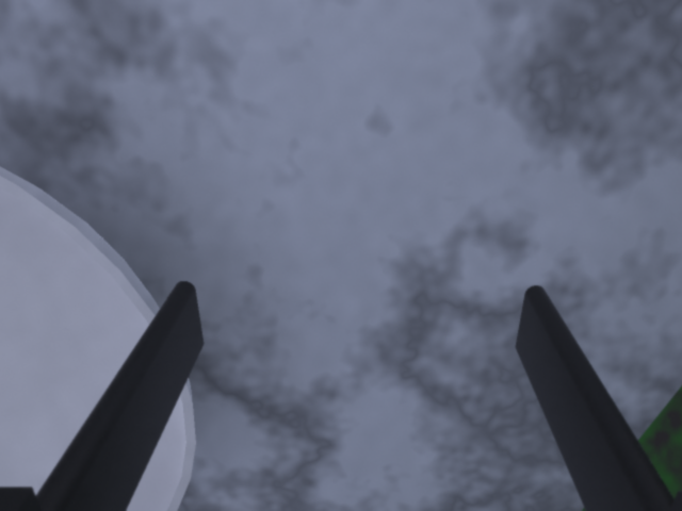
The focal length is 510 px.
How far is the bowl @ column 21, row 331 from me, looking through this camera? 19.9cm
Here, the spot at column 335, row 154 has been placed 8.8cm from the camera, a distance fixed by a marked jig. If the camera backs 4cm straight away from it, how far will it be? 12.8cm
